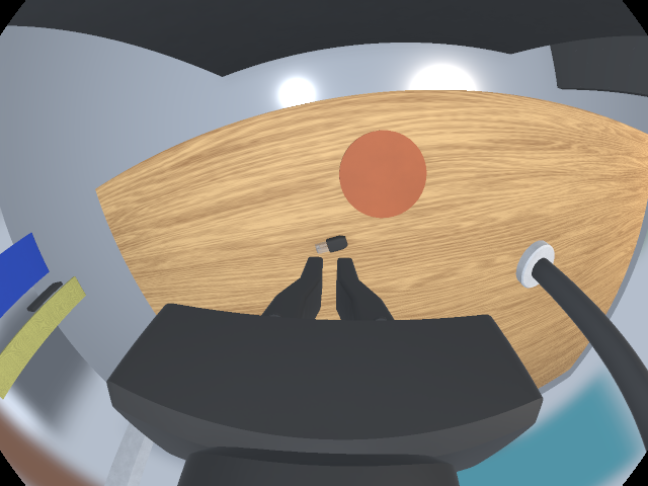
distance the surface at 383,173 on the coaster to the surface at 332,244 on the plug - 105 mm
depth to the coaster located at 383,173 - 260 mm
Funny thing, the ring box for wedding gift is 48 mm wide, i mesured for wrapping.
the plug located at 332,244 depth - 293 mm
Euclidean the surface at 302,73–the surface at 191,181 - 849 mm
